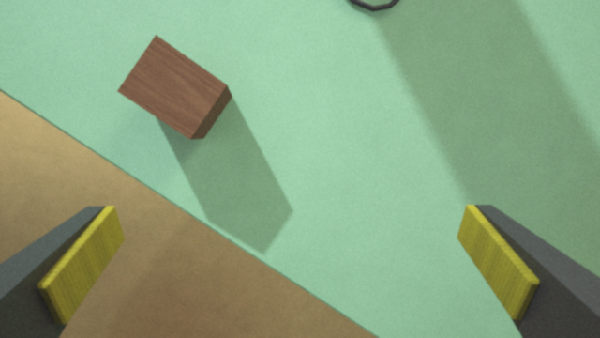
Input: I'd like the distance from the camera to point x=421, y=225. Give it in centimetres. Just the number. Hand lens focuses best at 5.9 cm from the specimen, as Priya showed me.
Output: 26
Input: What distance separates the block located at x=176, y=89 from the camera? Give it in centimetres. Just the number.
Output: 17.6
